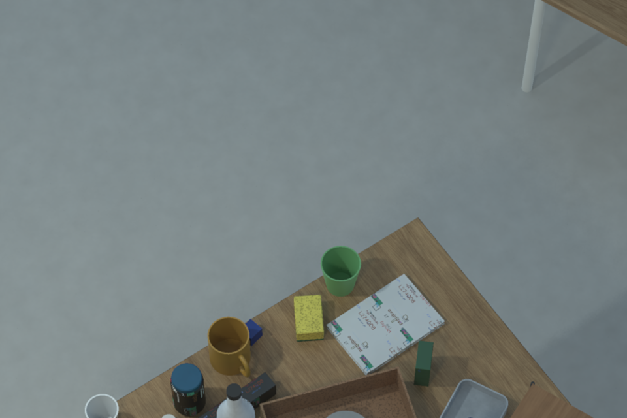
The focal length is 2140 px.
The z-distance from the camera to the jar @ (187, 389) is 4.36 meters.
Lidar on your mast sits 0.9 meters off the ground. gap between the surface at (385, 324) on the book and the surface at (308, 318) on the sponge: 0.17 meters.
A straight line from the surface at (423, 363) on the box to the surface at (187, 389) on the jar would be 0.5 meters long.
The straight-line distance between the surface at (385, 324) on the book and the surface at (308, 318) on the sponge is 0.17 meters.
